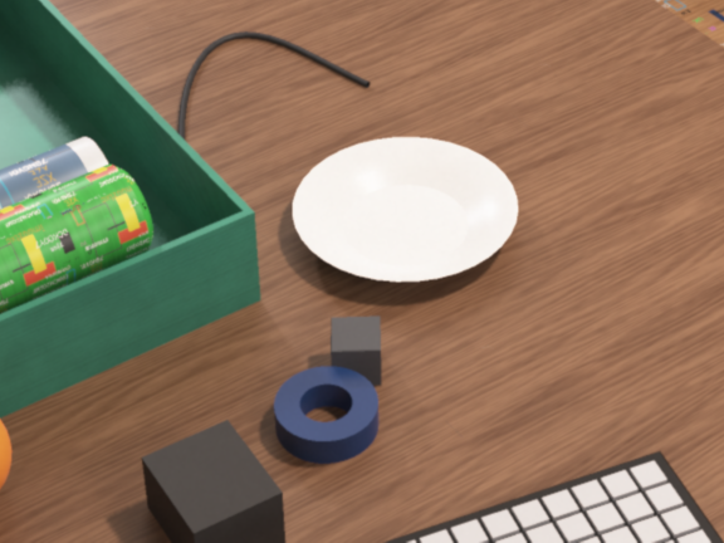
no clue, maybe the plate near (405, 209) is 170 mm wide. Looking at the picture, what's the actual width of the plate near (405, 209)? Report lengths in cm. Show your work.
Depth ≈ 133.3 cm
Opposite edges: (293, 209), (517, 209)
Apparent size = 517 - 293 = 224 px
Focal length ≈ 1950 px
Real size = depth × apparent size / focal length = 133.3 × 224 / 1950 = 15.3 cm
